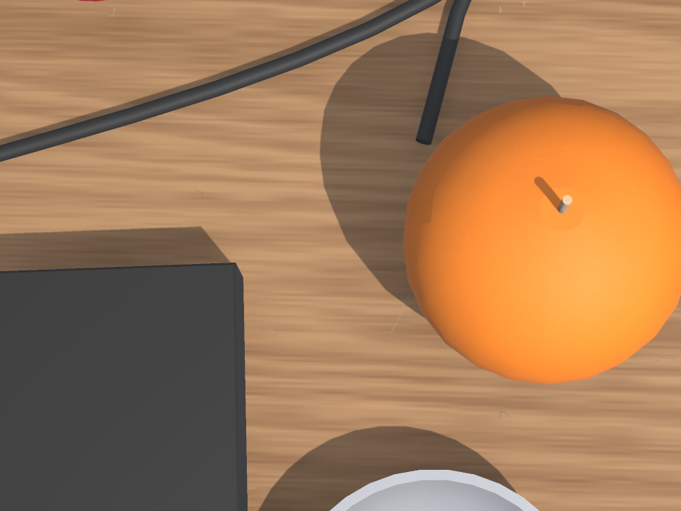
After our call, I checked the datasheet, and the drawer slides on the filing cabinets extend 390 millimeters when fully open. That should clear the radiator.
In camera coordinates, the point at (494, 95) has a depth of 456 millimeters.
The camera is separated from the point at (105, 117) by 453 millimeters.
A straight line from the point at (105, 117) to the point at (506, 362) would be 155 millimeters long.
